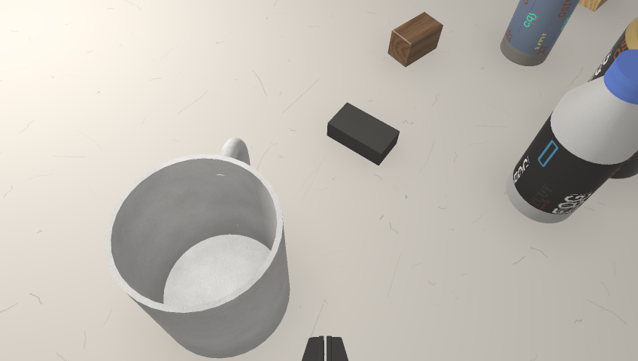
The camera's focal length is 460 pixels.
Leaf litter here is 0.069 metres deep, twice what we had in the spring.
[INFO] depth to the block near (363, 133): 0.373 metres
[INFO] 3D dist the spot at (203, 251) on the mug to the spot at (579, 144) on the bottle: 0.257 metres
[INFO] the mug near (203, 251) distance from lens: 0.329 metres
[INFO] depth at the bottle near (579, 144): 0.279 metres
